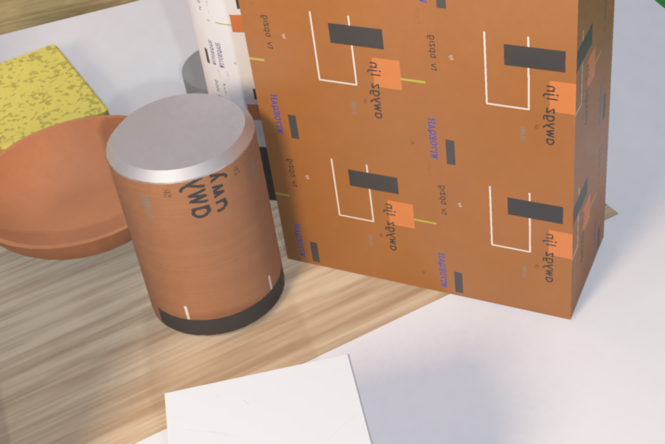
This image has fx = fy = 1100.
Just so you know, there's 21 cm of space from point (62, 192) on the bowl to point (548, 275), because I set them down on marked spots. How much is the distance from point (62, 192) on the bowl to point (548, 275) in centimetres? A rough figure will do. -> 21
